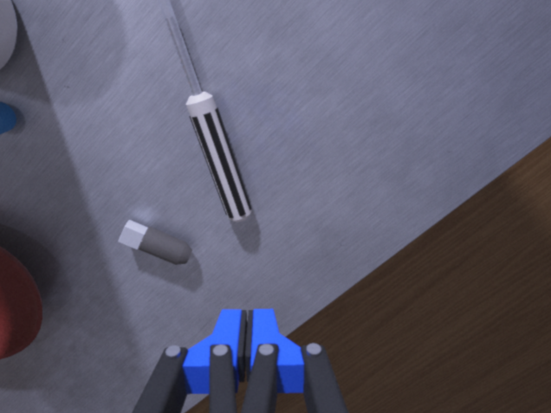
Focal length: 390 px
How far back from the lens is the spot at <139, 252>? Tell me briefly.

Seen from the camera, the spot at <139, 252> lies at a depth of 26.5 centimeters.

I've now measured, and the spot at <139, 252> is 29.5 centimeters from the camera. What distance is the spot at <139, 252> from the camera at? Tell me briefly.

Seen from the camera, the spot at <139, 252> lies at a depth of 29.5 centimeters.

